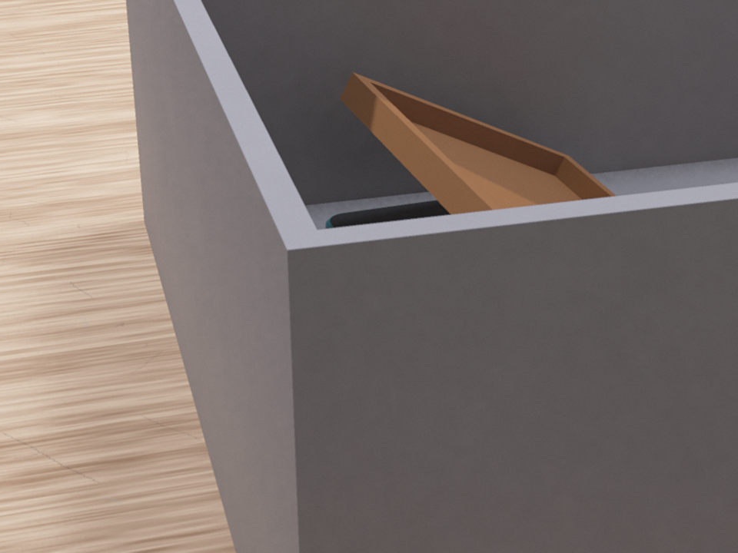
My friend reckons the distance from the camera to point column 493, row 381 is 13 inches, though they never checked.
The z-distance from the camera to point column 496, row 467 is 15.5 inches.
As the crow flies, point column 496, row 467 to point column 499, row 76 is 16.3 inches.
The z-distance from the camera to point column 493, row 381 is 15.1 inches.
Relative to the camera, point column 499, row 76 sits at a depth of 30.7 inches.
